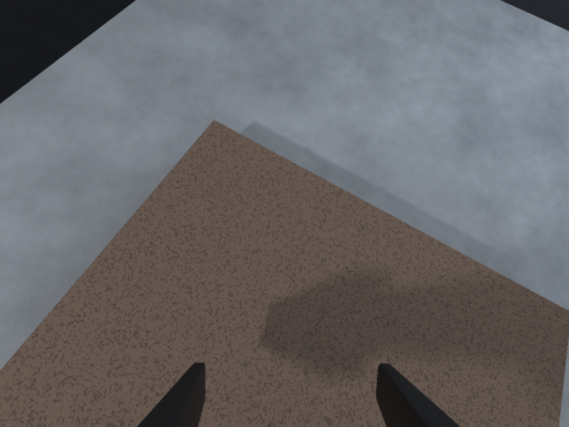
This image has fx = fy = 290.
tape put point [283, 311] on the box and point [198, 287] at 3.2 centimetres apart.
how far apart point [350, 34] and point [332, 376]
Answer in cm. 21.4 centimetres
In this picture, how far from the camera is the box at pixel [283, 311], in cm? 10.7 centimetres
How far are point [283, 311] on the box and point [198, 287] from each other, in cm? 3.2 centimetres
